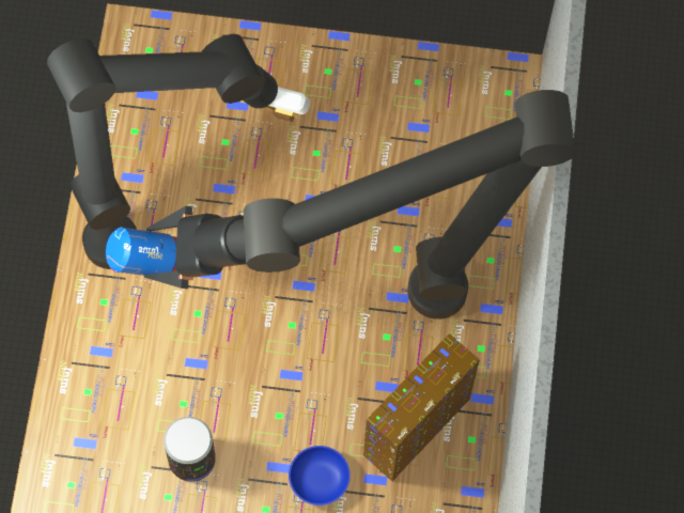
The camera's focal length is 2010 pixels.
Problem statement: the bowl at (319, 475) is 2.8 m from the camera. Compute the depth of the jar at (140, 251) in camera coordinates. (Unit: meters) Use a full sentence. The camera is separated from the jar at (140, 251) by 2.65 m.
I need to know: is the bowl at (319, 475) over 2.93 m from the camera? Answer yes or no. no
